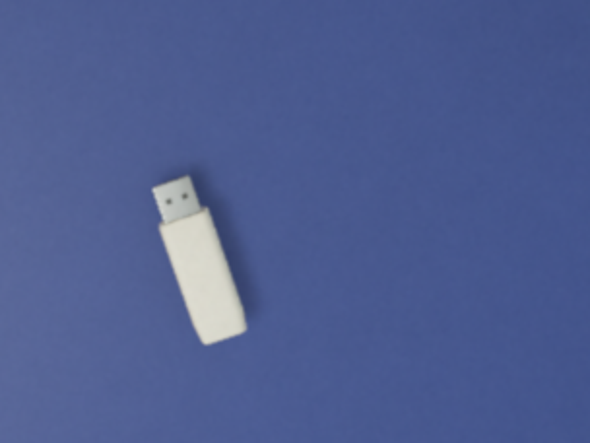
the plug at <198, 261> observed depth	12.1 in
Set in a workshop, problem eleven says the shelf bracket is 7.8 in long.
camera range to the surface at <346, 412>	13.1 in
